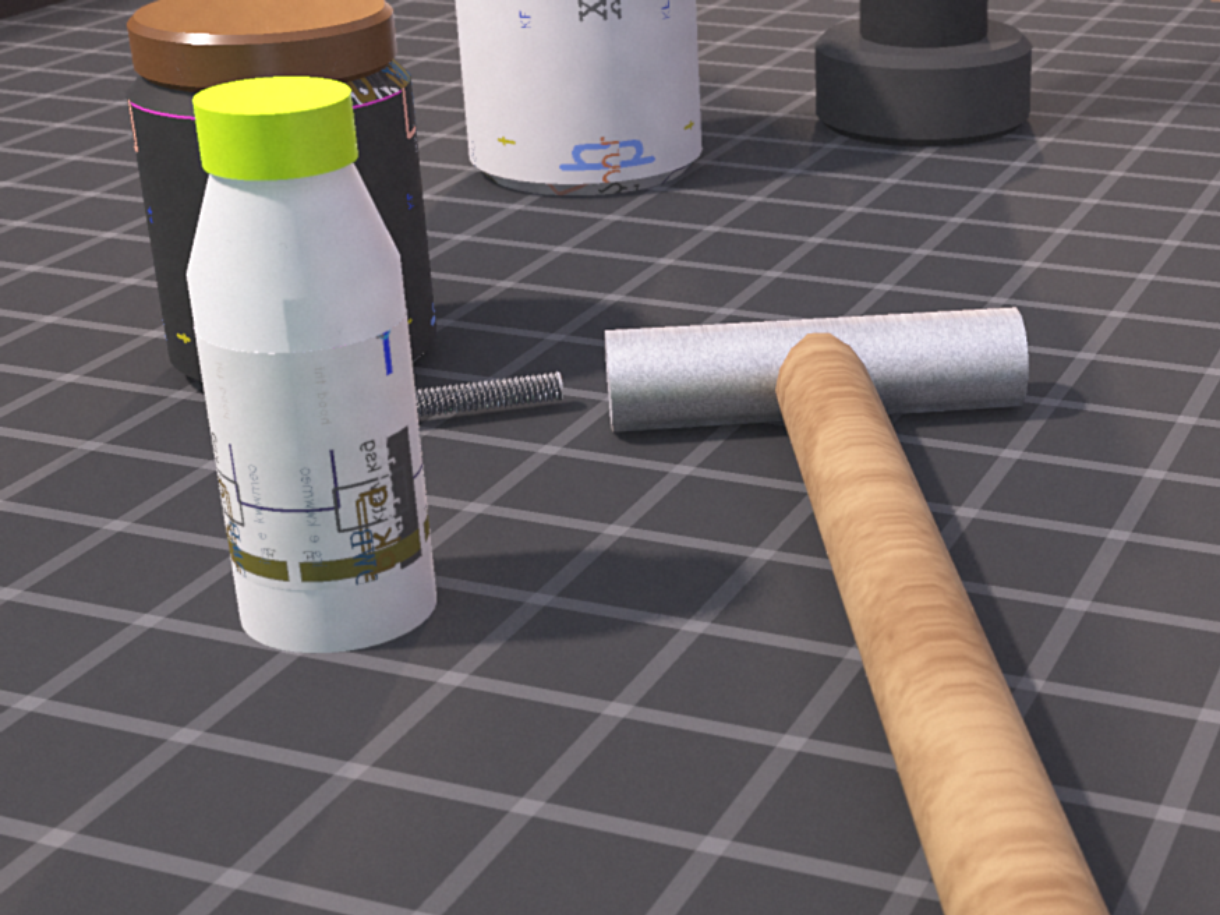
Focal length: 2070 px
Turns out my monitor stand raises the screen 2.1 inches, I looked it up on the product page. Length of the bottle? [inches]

5

